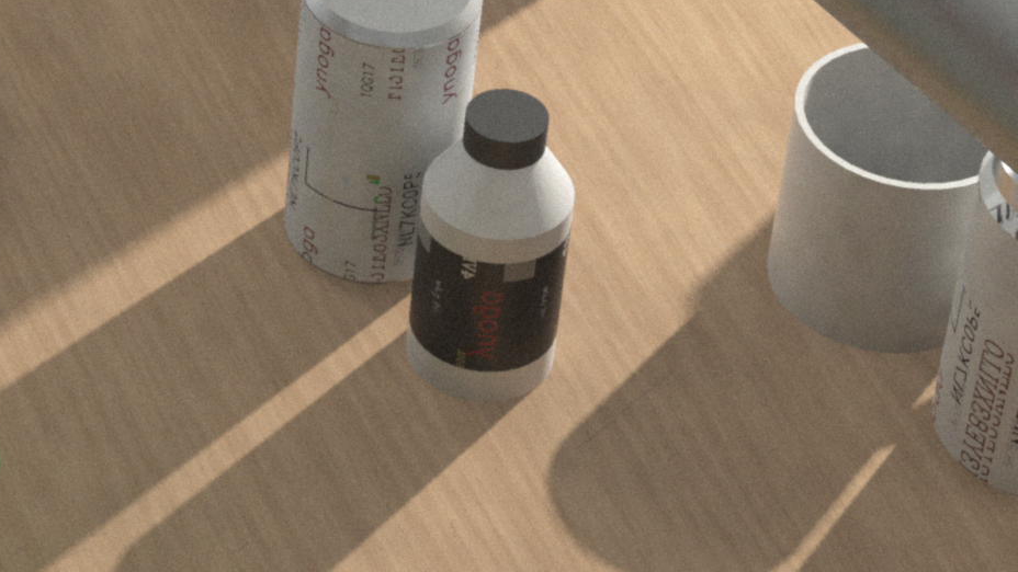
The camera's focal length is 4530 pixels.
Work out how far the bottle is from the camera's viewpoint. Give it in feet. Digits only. 5.3
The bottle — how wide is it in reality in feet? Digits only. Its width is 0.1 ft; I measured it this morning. 0.1
